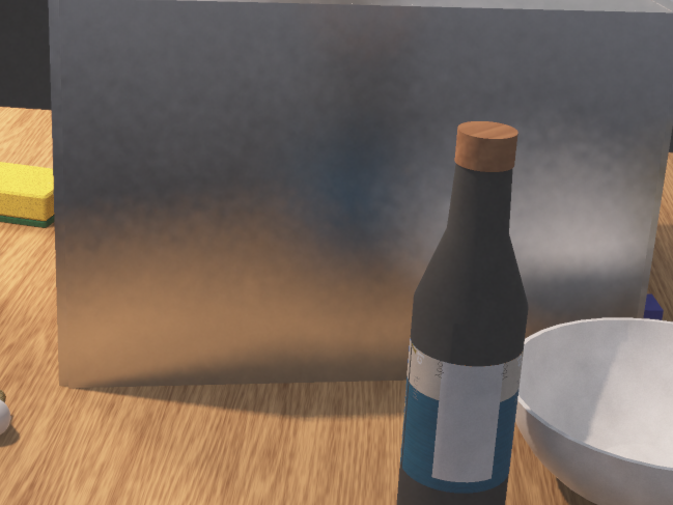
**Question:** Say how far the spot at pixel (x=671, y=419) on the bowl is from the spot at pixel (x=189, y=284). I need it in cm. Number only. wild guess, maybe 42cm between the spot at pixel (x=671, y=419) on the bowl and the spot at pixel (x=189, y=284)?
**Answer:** 32.1

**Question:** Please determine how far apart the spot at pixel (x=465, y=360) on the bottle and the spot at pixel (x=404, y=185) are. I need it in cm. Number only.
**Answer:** 20.2

